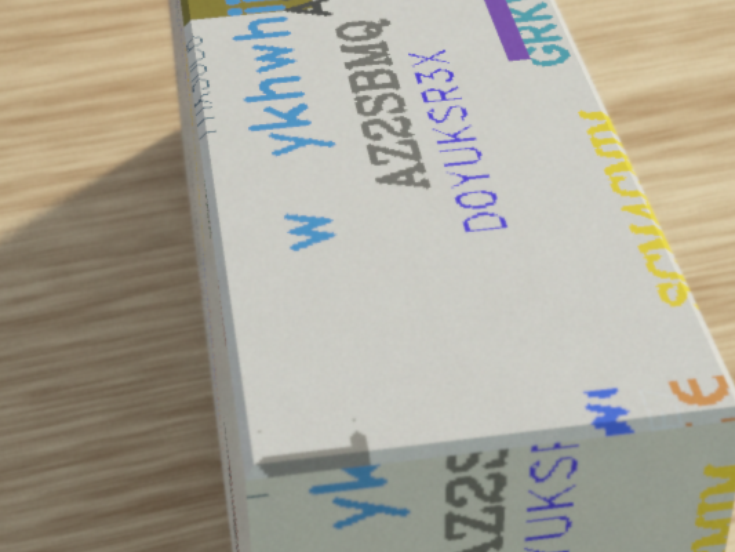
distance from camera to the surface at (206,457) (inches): 10
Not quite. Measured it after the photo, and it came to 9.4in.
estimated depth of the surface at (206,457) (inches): 9.4
